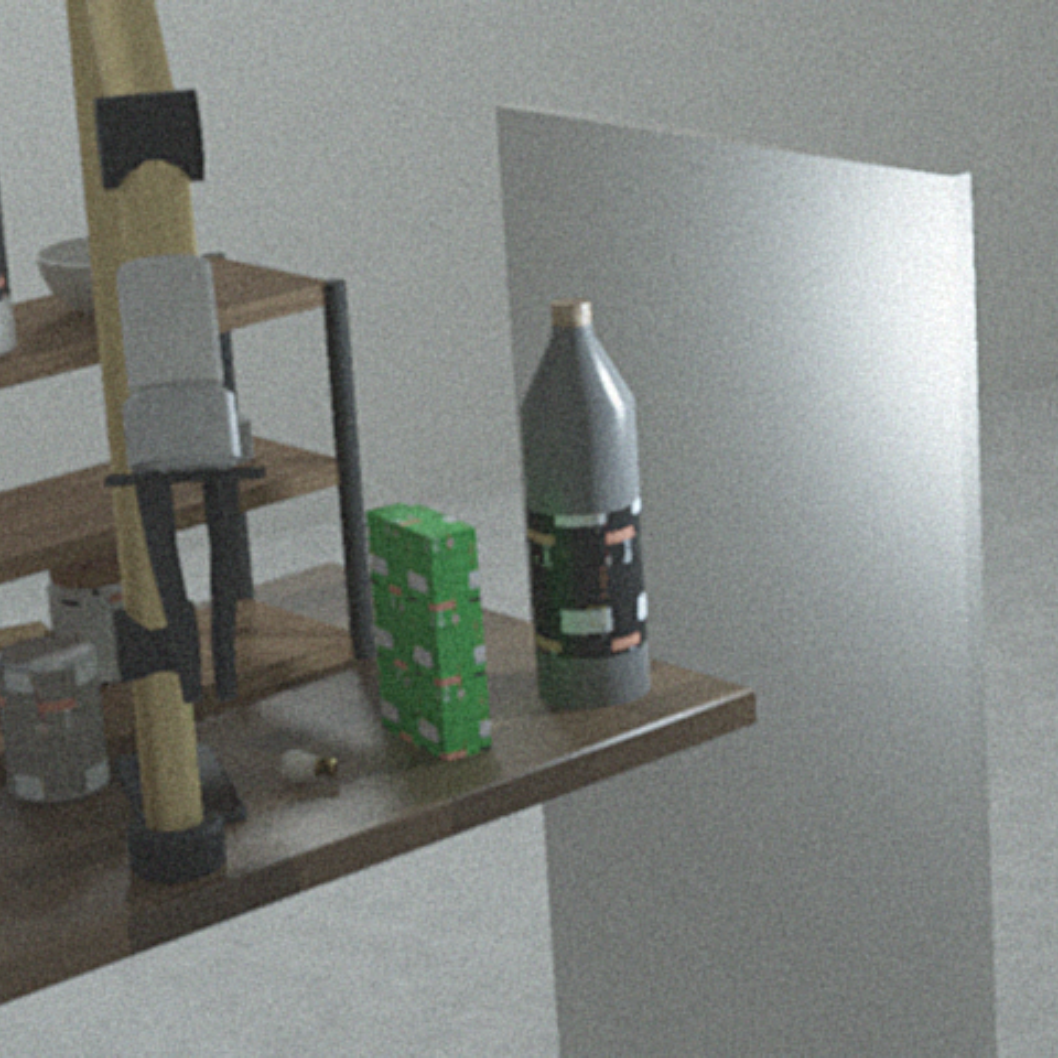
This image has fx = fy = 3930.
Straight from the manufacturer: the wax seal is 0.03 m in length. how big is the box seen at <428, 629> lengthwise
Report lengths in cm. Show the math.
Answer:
Depth ≈ 292.5 cm
Edge pixels: (419, 506), (438, 757)
Apparent size = √((438 − 419)² + (757 − 506)²) = 252 px
Real size = depth × apparent size ÷ focal length = 292.5 × 252 ÷ 3930 = 18.8 cm
